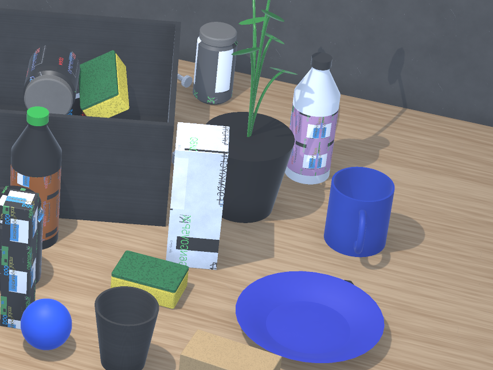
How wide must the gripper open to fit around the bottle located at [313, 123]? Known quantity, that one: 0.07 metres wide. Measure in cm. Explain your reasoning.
Physical span ~ 7.0 cm (as stated)
So the width is 7.0 cm.
